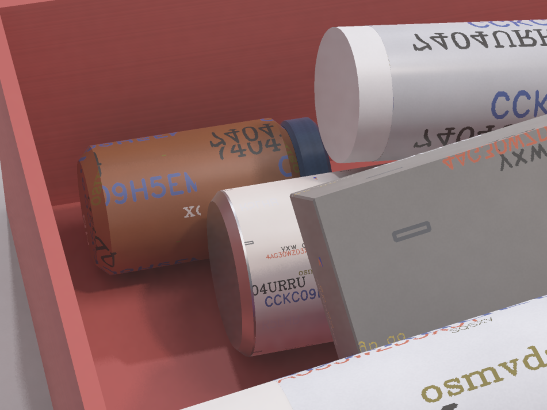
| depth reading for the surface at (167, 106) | 852 mm |
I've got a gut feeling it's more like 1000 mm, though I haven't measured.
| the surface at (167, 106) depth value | 852 mm |
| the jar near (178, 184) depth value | 795 mm |
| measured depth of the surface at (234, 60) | 846 mm |
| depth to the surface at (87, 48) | 821 mm |
